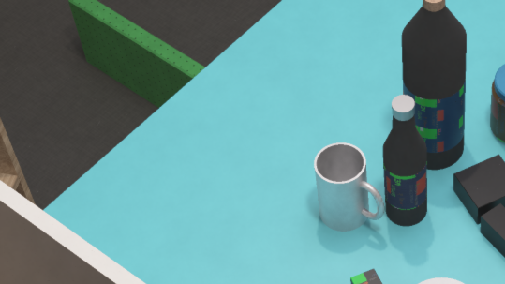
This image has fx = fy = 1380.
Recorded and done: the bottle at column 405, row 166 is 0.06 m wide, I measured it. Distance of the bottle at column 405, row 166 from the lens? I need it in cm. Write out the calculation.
True span ≈ 6.0 cm (given)
Edge pixels: (384, 161), (427, 159)
Span in the image = √((427 - 384)² + (161 - 159)²) = 43 px
Depth = focal length · true span / span in the image = 1380 · 6.0 / 43 = 192.6 cm
